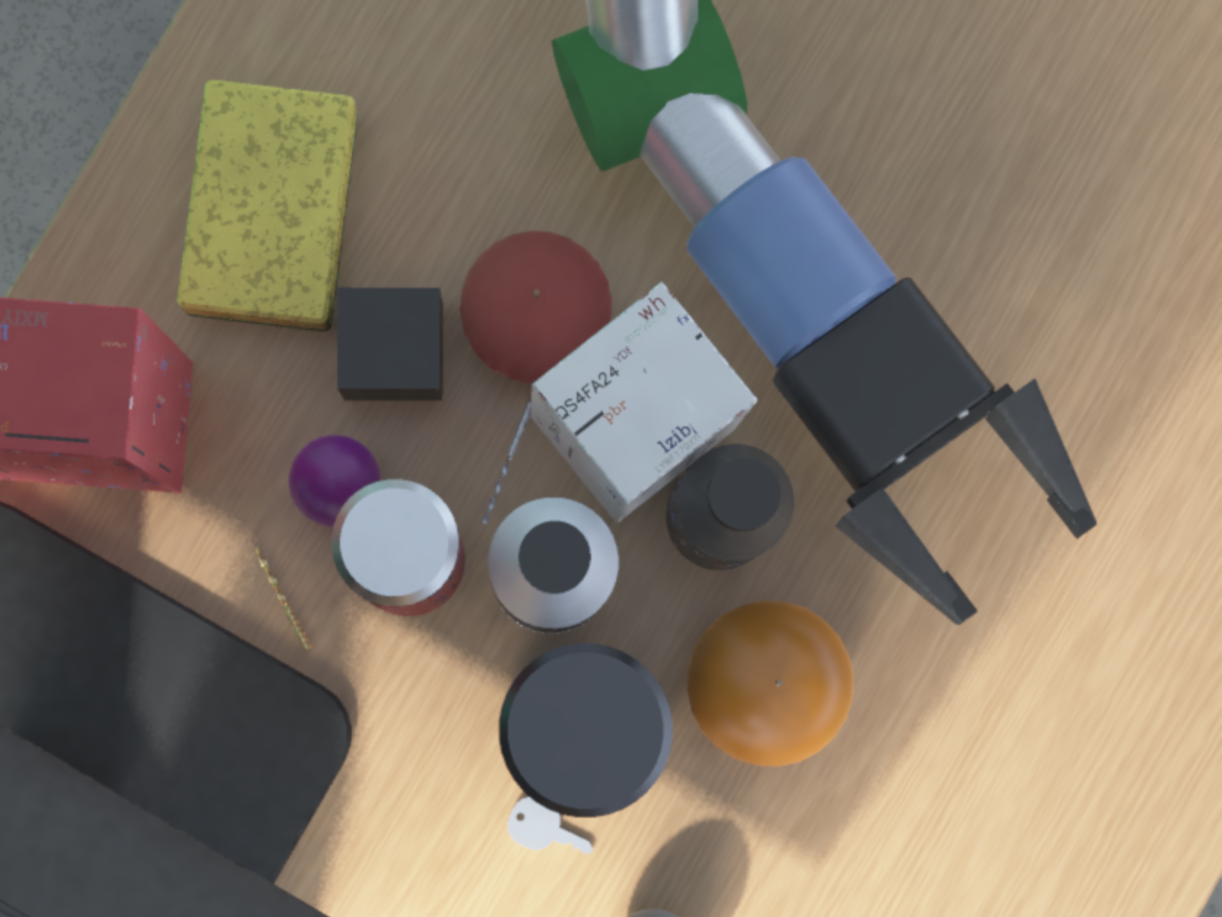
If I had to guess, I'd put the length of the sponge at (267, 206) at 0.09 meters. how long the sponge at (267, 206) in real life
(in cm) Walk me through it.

Depth ≈ 114.1 cm
Edges: (253, 323), (282, 89)
Size in the image = √((282 − 253)² + (323 − 89)²) = 236 px
Focal length ≈ 2470 px
Actual size = depth × size in the image / focal length = 114.1 × 236 / 2470 = 10.9 cm
